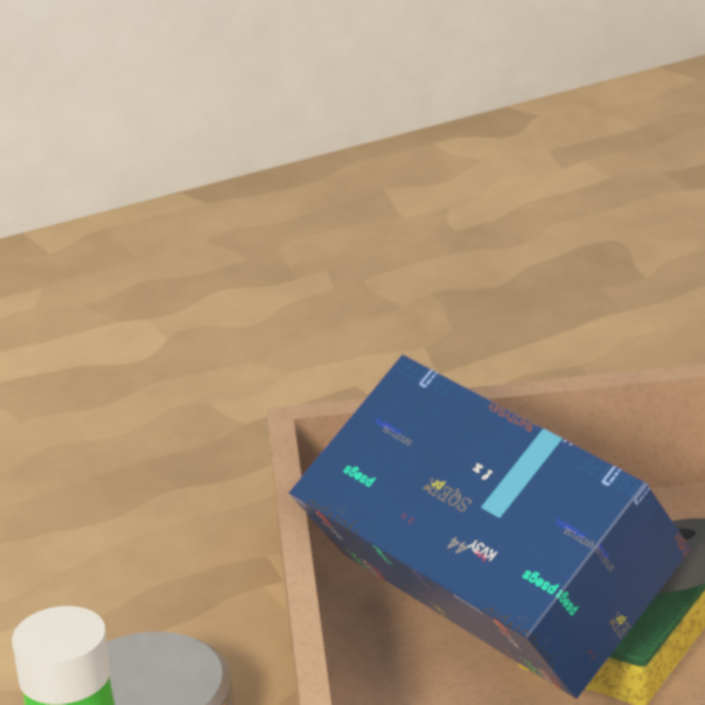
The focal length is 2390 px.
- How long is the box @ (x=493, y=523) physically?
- Looks like 0.186 metres.
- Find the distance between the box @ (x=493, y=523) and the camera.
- Estimated at 1.162 metres.
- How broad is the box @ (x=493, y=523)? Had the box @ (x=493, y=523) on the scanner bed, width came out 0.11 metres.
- I'll go with the given 0.11 metres.
